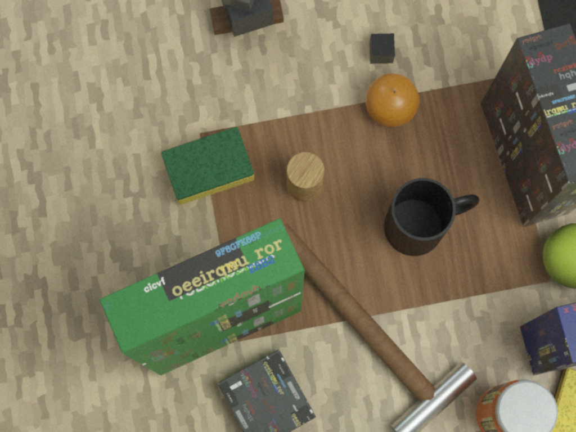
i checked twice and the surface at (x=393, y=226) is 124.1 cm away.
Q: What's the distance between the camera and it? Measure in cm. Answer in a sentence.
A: The depth is 124.1 cm.
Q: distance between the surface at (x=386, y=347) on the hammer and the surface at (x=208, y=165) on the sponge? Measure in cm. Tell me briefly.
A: Straight line: 29.7 cm.
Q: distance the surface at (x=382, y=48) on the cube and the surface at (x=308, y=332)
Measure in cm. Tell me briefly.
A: Straight line: 35.3 cm.
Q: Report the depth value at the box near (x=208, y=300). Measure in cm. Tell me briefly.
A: 99.5 cm from the camera.
